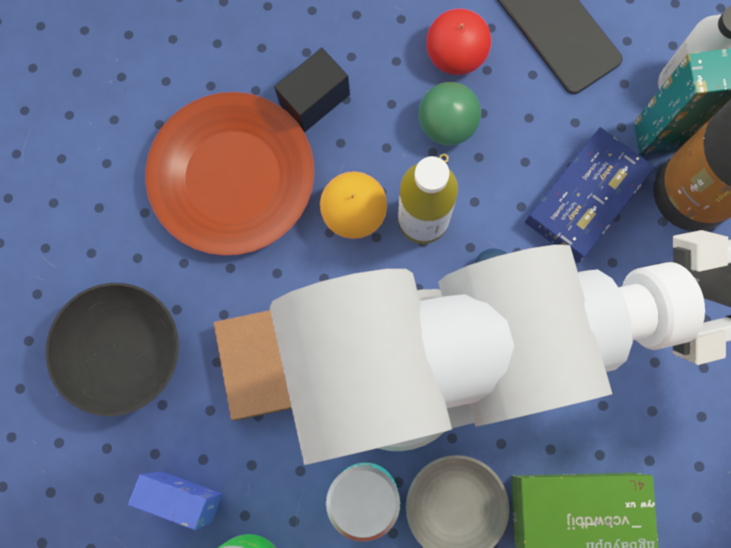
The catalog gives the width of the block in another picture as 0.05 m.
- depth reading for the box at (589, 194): 0.94 m.
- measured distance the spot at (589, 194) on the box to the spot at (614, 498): 0.31 m.
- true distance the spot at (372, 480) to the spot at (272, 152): 0.38 m.
